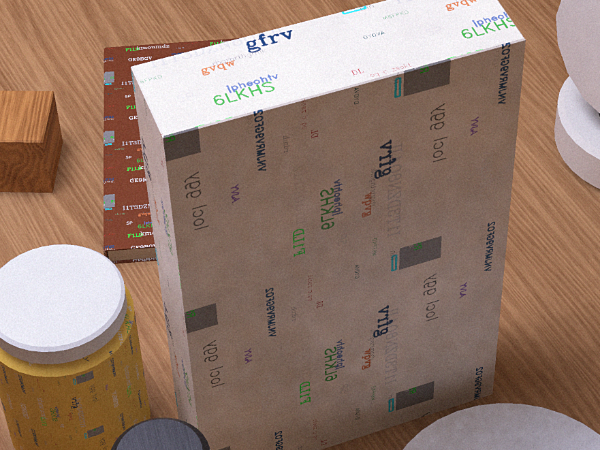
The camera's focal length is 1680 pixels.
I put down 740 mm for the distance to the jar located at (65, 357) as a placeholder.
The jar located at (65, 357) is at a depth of 933 mm.
